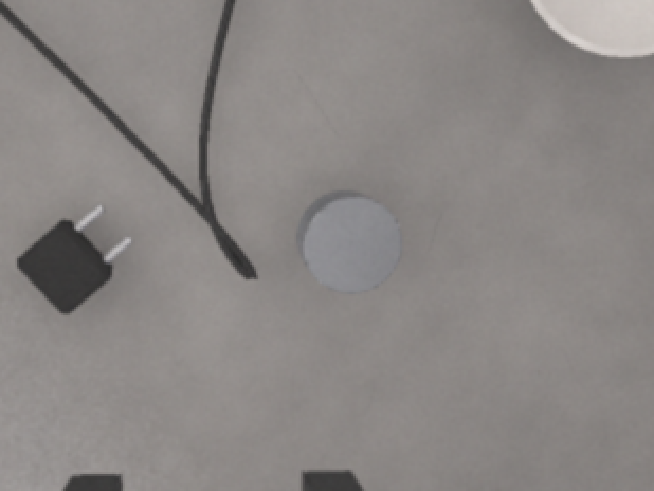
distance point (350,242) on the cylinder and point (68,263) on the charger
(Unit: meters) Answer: Approximately 0.125 m.
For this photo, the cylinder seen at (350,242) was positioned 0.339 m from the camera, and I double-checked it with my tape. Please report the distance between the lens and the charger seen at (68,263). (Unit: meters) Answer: Approximately 0.326 m.
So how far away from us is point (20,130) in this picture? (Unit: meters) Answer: Approximately 0.326 m.
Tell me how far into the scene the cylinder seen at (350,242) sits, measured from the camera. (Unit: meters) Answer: 0.339 m.
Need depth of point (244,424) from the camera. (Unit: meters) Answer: Approximately 0.372 m.
